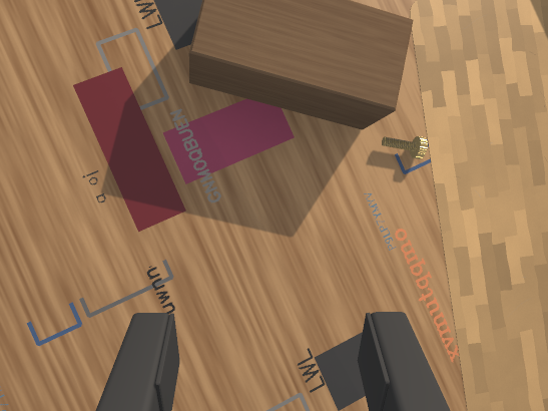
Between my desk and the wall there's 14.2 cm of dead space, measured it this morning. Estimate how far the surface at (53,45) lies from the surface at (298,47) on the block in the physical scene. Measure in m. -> about 0.145 m
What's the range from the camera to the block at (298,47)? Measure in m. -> about 0.239 m
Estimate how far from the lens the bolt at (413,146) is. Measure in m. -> about 0.293 m
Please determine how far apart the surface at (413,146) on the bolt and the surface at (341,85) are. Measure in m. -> about 0.078 m
